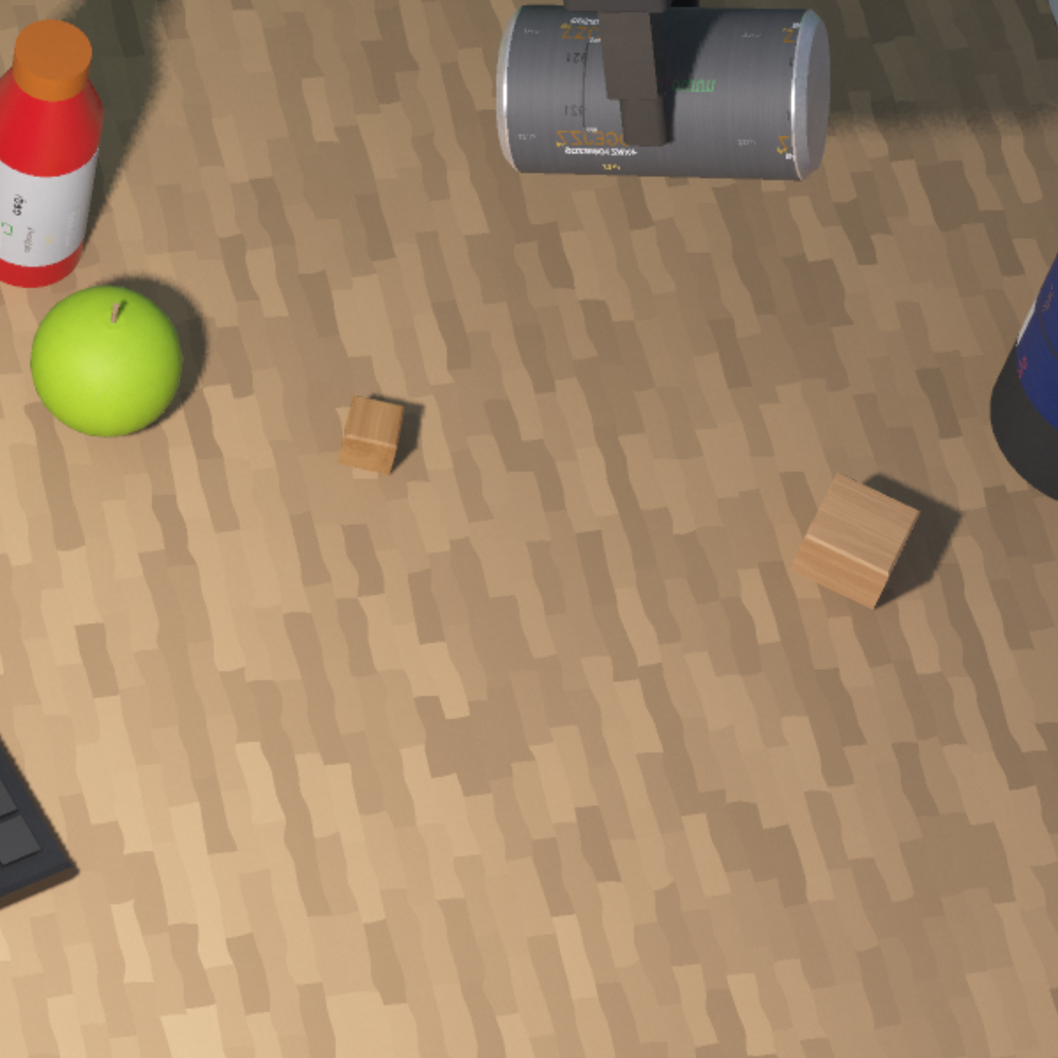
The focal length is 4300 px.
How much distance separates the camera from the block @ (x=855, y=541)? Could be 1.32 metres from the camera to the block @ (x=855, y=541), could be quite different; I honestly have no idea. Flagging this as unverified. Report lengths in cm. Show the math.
Physical size ≈ 3.7 cm
Edges: (813, 520), (895, 560)
Size in the image = √((895 - 813)² + (560 - 520)²) = 91 px
Depth = focal length × physical size / size in the image = 4300 × 3.7 / 91 = 174.8 cm
